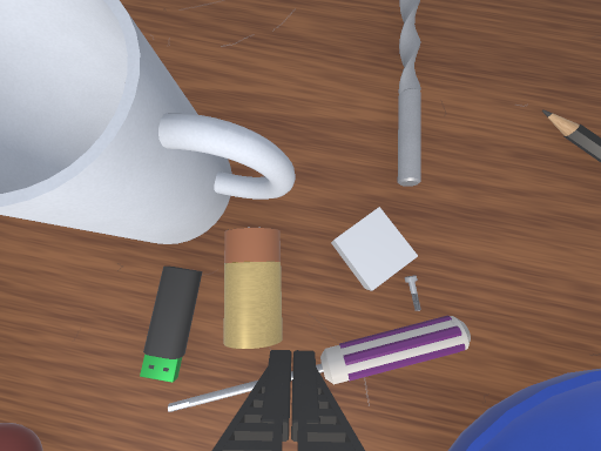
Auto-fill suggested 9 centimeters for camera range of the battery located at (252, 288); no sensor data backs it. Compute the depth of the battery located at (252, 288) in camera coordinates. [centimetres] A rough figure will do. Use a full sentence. The battery located at (252, 288) is at a depth of 12 centimeters.
